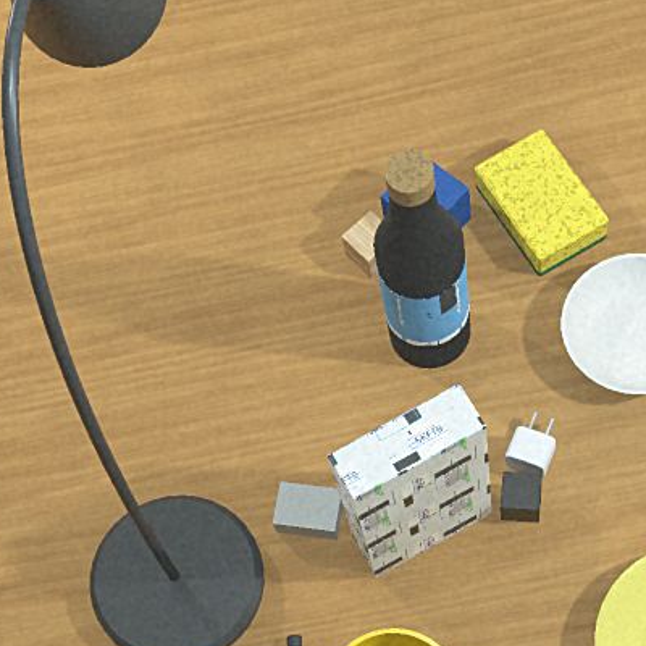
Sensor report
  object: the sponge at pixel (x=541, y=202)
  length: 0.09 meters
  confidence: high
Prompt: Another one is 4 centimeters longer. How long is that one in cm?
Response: Going by the figure you gave, it's 13 centimeters.

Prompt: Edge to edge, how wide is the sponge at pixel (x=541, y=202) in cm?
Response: 6.1 centimeters wide.

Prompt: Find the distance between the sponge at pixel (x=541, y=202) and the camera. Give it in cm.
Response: 116 centimeters from the camera.

